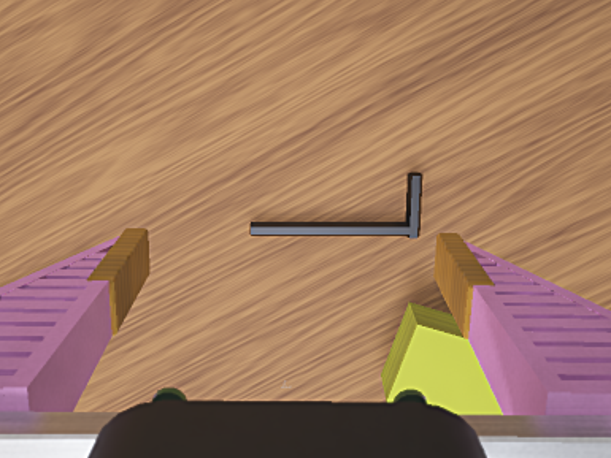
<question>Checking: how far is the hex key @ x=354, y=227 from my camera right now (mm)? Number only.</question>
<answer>260</answer>
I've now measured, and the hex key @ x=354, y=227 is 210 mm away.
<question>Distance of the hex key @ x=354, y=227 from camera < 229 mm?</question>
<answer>yes</answer>
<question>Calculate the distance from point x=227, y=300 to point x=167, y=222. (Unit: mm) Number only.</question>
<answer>35</answer>
